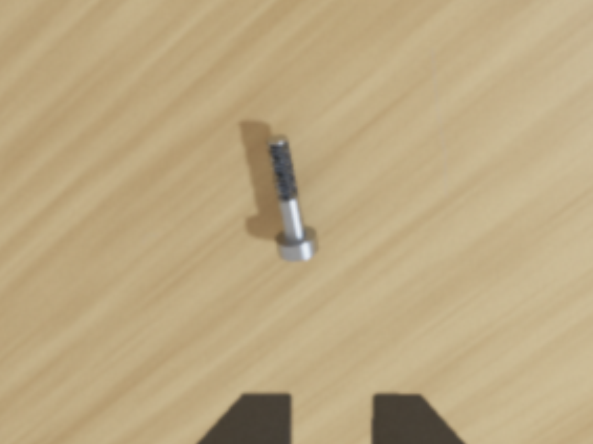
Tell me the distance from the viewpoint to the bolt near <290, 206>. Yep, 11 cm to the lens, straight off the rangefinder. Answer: 11 cm
